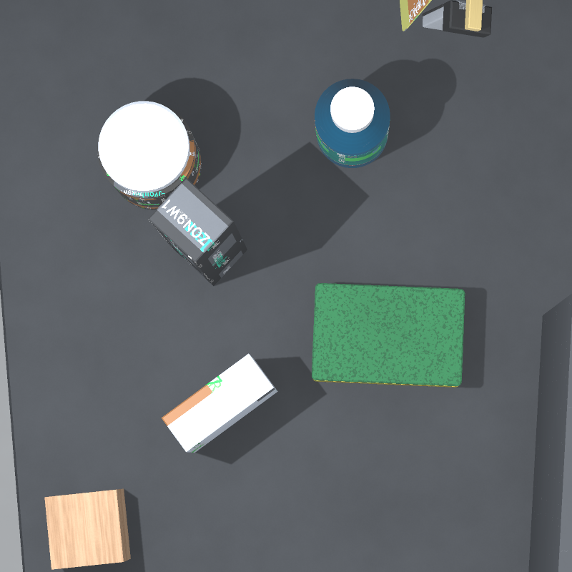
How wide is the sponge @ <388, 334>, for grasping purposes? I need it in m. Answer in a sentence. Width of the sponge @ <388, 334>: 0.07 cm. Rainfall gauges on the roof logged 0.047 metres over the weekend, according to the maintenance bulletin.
I think there's been a mix-up: it looks like 0.07 metres, not 0.07 cm.

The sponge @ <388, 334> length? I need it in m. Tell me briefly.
0.11 metres.

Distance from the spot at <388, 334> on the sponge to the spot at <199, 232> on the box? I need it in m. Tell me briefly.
approx 0.21 metres

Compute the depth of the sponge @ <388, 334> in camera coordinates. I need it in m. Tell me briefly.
About 1.58 metres from the camera.

